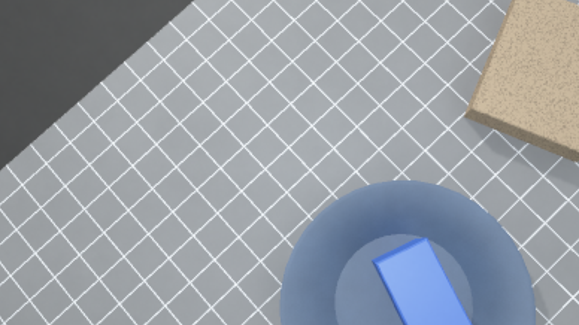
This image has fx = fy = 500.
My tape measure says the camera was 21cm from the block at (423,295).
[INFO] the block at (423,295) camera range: 21cm.
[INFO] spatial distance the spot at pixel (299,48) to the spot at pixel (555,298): 19cm.
